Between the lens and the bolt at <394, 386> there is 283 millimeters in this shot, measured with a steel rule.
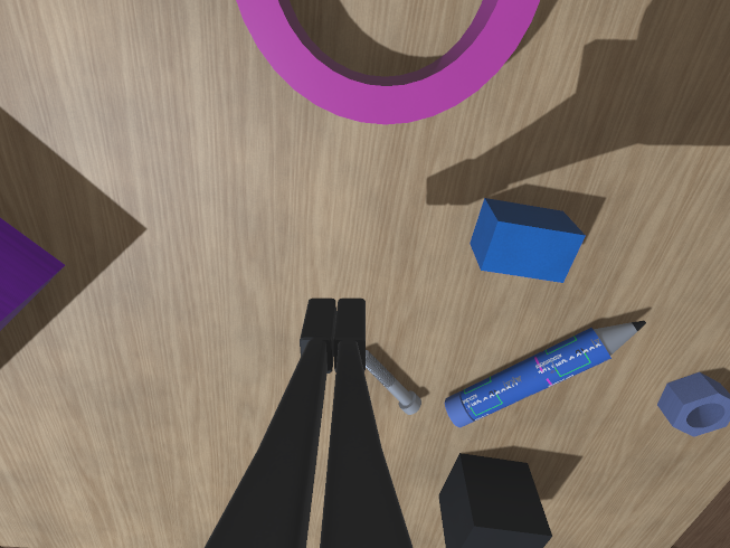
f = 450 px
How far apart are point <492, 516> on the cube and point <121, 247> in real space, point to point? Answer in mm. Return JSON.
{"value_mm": 283}
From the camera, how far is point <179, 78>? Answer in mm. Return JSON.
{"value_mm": 199}
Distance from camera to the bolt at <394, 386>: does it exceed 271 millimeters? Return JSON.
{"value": true}
